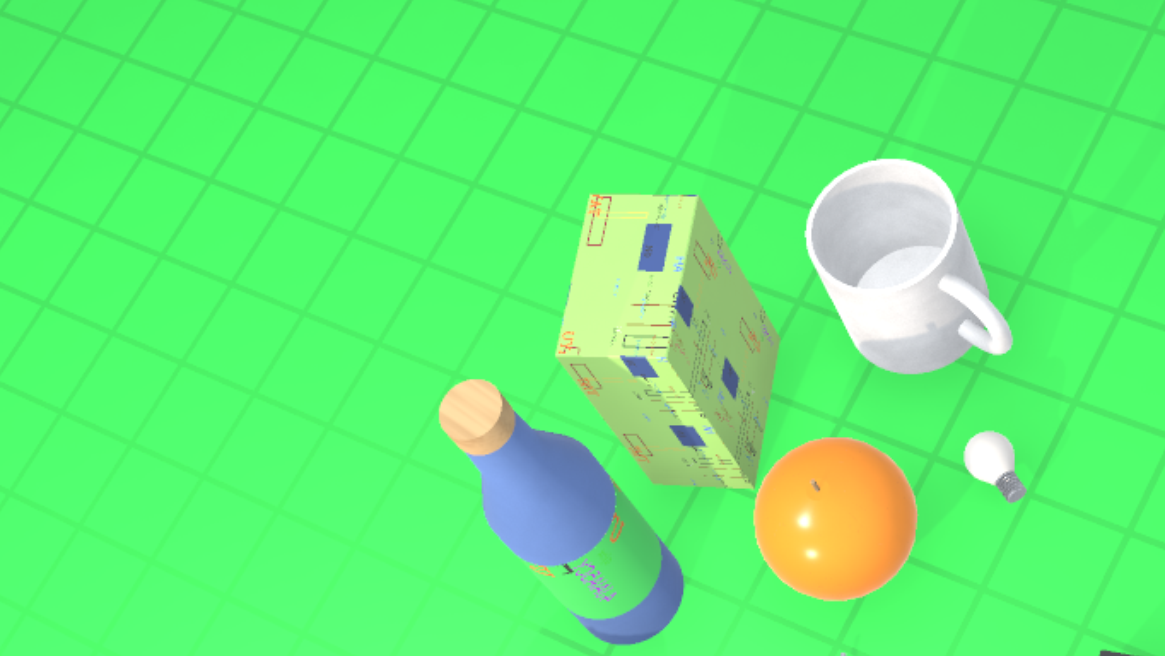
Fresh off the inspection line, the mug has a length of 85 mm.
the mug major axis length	85 mm
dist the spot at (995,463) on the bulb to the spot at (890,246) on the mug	110 mm
